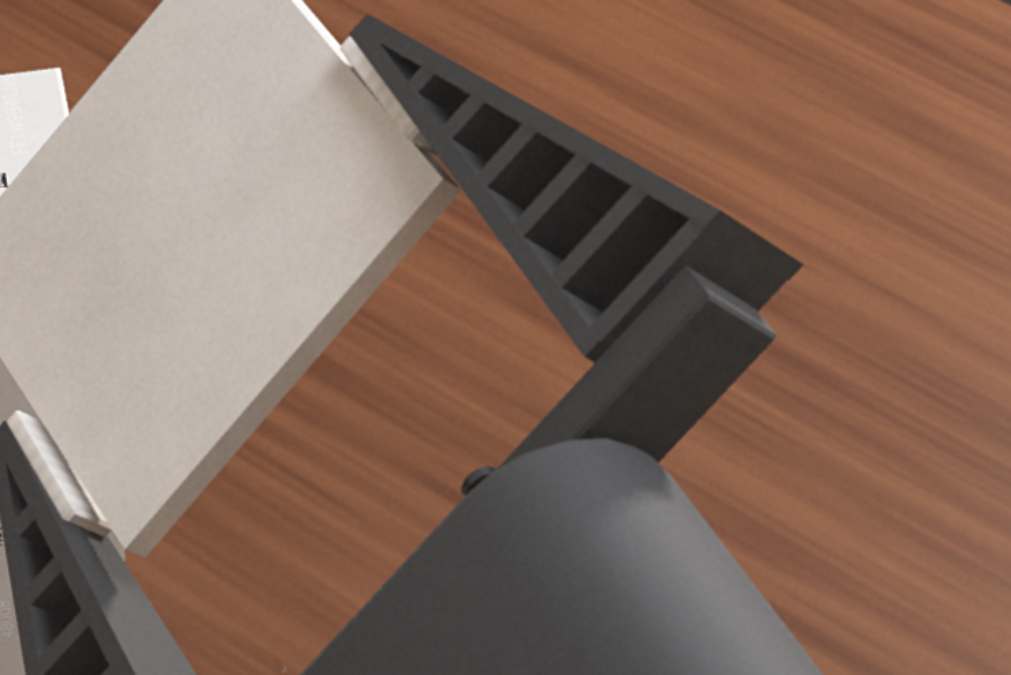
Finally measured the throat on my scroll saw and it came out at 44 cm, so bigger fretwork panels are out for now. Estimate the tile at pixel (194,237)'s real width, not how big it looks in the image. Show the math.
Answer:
Depth: about 46.3 cm
Endpoints: (37, 413), (344, 57)
Size in the image = sqrt((344 - 37)^2 + (413 - 57)^2) = 470 px
Focal length: about 3560 px
Real size = depth * size in the image / focal length = 46.3 * 470 / 3560 = 6.1 cm
